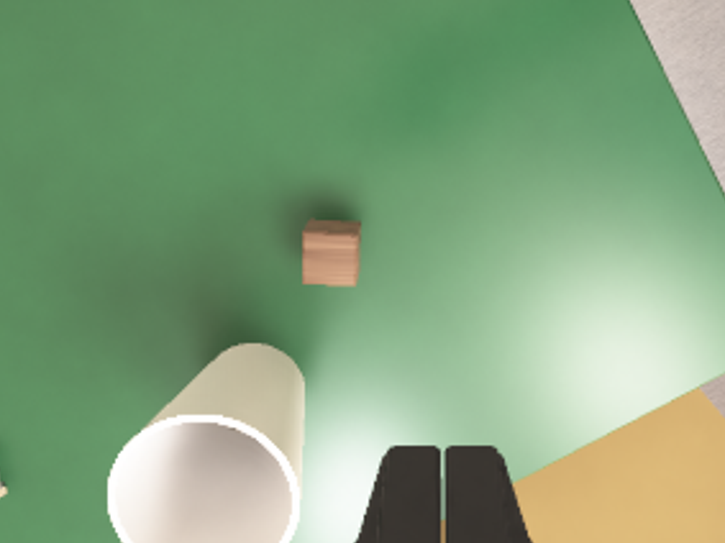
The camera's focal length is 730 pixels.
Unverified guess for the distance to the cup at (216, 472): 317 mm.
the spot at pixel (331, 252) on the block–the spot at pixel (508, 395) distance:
127 mm
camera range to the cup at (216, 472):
376 mm
